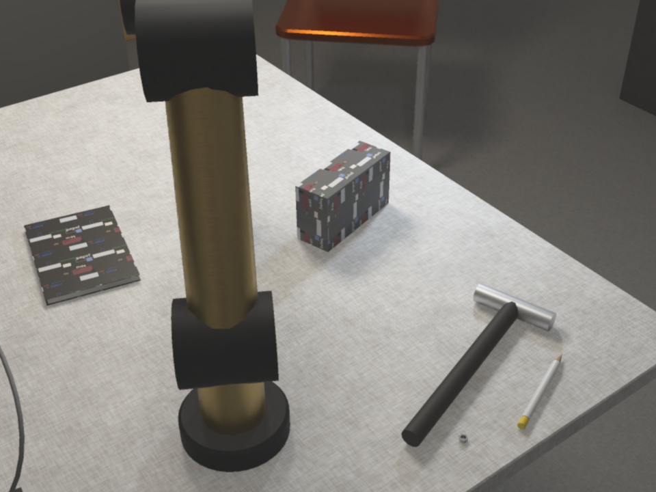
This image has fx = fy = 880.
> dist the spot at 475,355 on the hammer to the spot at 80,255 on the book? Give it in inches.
Roughly 23.3 in.
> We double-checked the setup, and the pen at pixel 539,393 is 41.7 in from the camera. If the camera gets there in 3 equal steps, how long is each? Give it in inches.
13.9 in.
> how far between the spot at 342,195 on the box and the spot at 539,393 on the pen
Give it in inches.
Roughly 16.1 in.
